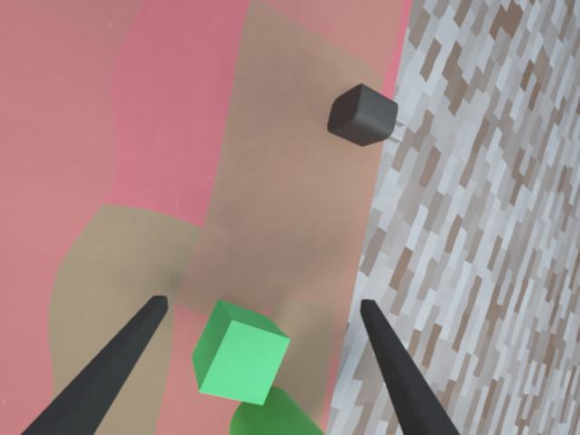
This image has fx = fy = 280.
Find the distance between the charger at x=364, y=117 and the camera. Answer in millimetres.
178 mm
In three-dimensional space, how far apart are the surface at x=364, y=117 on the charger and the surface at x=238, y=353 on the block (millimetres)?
157 mm
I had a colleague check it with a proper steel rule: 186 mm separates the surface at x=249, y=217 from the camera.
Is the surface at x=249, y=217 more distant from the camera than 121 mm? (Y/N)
Y
